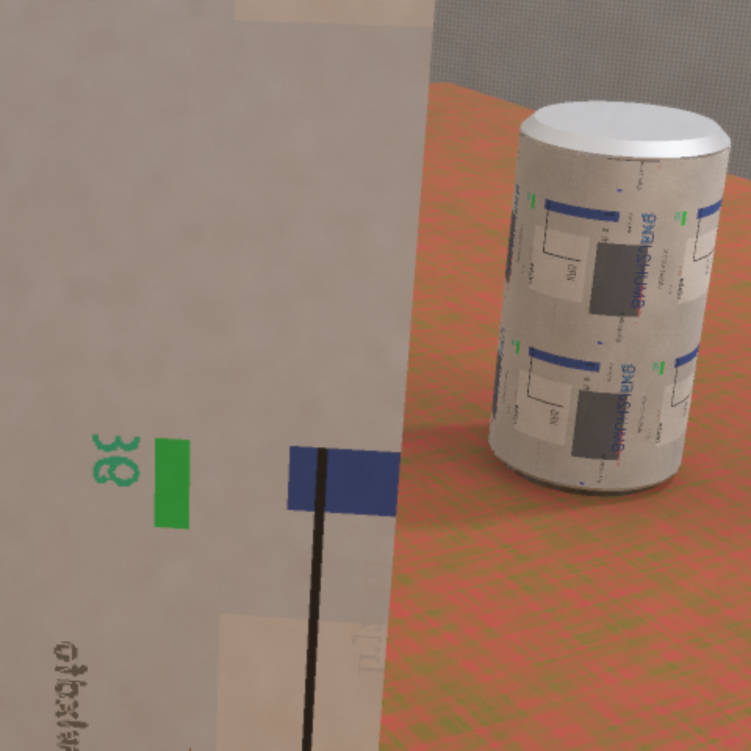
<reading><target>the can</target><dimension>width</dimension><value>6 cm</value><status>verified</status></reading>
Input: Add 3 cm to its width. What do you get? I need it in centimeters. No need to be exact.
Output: 9 cm
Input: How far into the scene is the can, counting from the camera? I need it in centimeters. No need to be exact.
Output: ~44 cm
